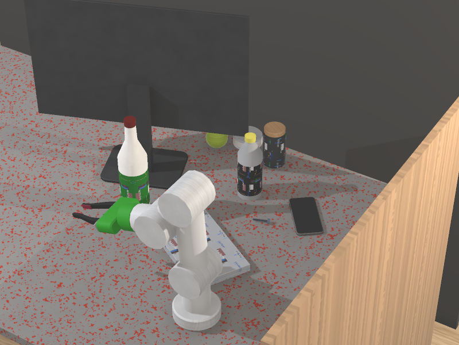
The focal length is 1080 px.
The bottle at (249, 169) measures 0.07 metres across.
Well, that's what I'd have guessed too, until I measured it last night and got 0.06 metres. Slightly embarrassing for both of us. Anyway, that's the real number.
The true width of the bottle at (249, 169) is 0.06 metres.
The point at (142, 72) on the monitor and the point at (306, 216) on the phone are 0.53 metres apart.
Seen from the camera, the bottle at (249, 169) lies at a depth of 2.61 metres.
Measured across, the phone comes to 0.07 metres.
